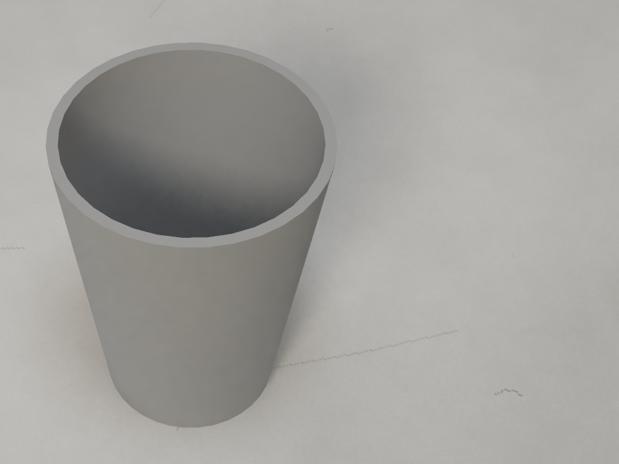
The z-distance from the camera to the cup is 0.353 metres.
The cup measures 0.067 metres across.
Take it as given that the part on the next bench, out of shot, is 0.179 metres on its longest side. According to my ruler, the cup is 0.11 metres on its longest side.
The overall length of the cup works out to 0.11 metres.
